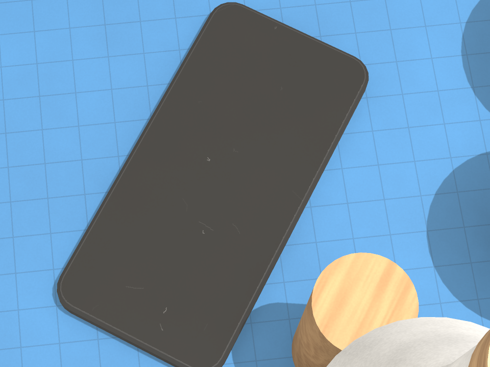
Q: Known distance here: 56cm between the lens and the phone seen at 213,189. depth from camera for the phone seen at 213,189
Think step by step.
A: Depth ~ 56.0 cm (your figure)
There's nothing to calculate: the depth is 56.0 cm.
